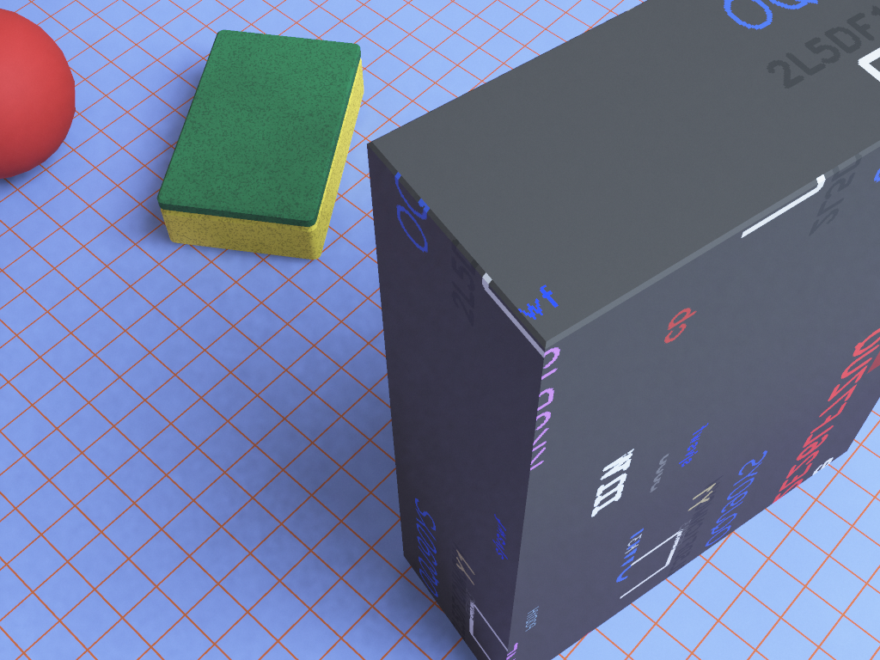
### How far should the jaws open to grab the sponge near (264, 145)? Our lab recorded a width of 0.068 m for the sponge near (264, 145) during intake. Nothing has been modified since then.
0.068 m

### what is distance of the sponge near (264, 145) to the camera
0.486 m

